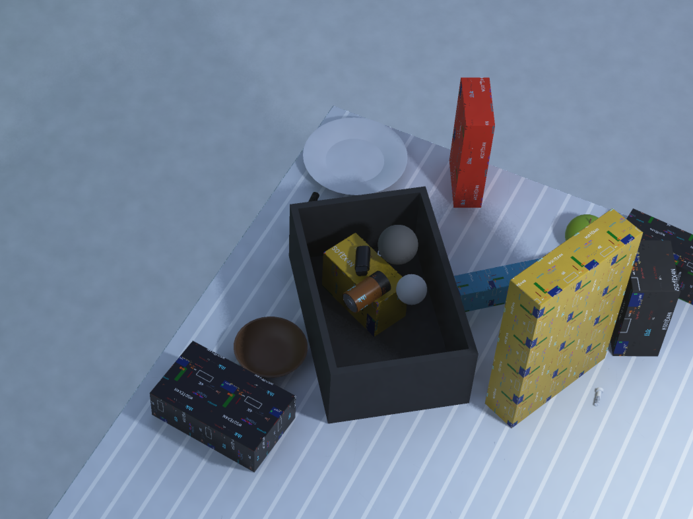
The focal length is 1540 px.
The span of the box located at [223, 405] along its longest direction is 18 centimetres.
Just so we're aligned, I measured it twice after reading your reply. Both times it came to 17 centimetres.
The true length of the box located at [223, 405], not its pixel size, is 17 centimetres.
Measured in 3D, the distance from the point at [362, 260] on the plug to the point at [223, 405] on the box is 28 centimetres.
